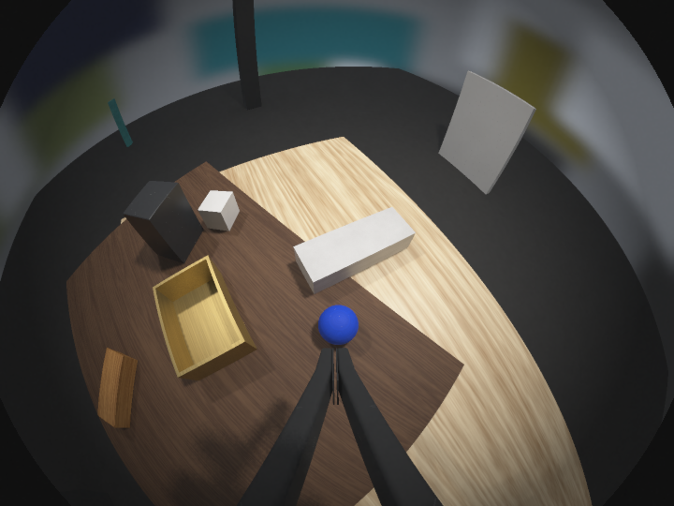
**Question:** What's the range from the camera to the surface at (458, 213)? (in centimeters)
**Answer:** 136.5 cm

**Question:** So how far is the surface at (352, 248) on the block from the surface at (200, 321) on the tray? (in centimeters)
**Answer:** 19.5 cm

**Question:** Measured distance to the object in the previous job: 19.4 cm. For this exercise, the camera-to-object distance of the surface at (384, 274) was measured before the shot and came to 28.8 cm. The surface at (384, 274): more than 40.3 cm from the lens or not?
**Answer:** nope

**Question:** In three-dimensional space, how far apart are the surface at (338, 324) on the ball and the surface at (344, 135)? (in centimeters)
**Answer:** 202.3 cm

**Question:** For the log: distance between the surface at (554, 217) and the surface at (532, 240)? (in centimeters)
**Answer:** 77.3 cm

